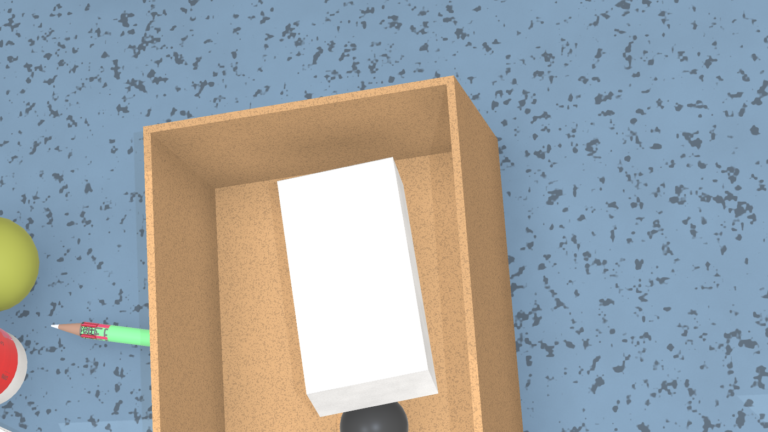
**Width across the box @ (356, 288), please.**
~0.08 m

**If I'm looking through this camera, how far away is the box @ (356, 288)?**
~1.29 m

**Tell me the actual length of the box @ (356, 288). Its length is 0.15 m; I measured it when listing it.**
0.15 m

